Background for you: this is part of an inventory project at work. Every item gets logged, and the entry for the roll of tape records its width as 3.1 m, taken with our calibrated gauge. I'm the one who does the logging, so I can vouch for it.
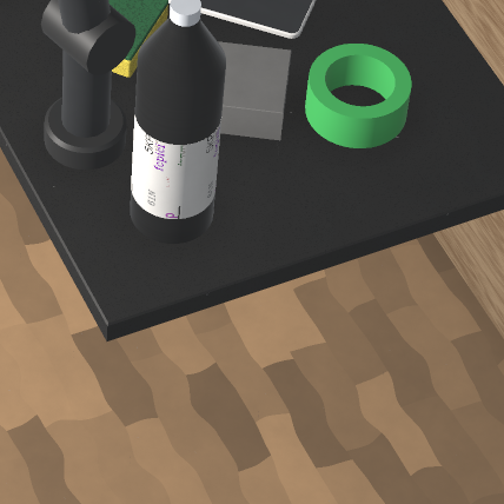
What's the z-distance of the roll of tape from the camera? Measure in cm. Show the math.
3.1 m can't be right, so I'll go by the picture.
Real size ≈ 10.8 cm
Endpoints: (308, 88), (408, 103)
Size in the image = √((408 − 308)² + (103 − 88)²) = 101 px
Focal length ≈ 2720 px
Depth = focal length × real size ÷ size in the image = 2720 × 10.8 ÷ 101 = 290.9 cm
